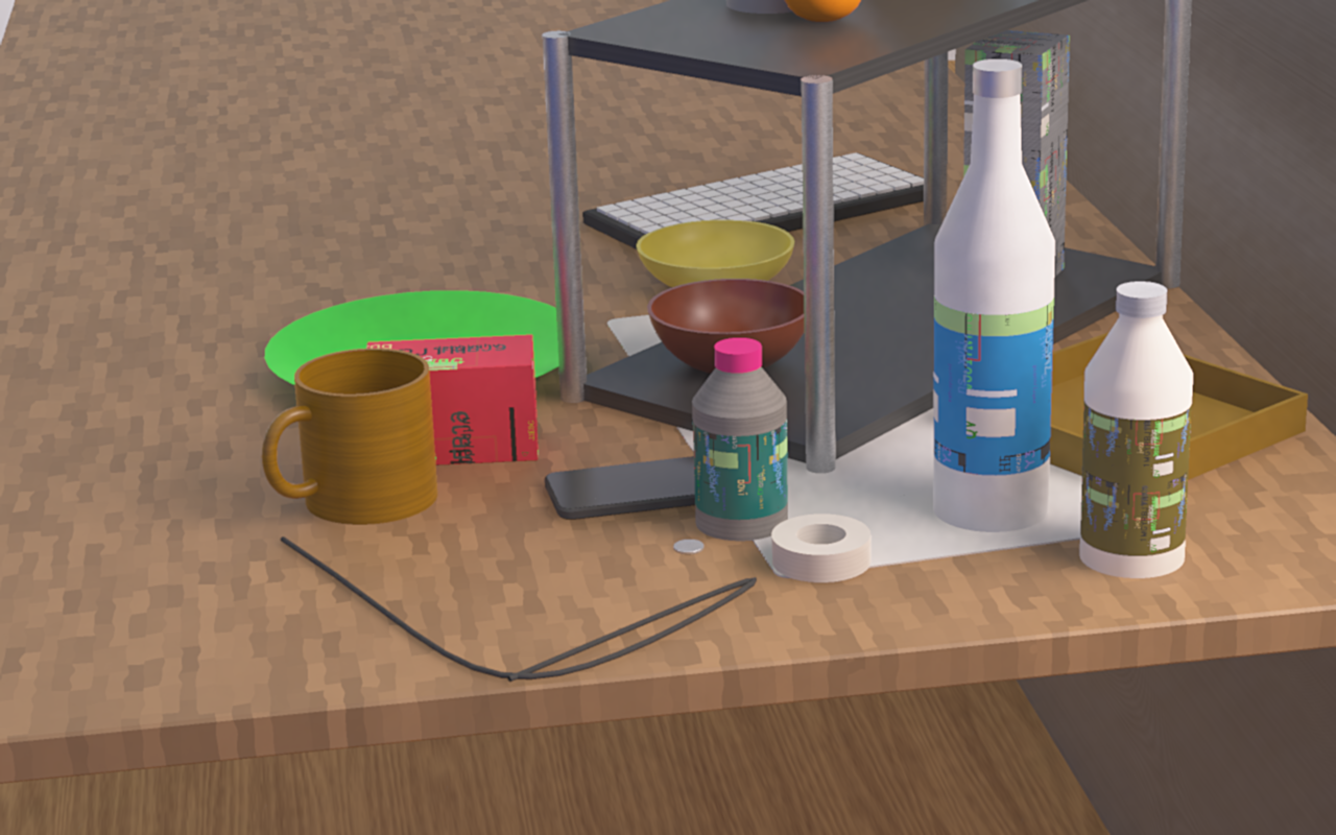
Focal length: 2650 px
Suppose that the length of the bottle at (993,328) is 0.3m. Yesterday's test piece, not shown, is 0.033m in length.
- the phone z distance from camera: 1.8m
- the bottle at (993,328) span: 0.3m
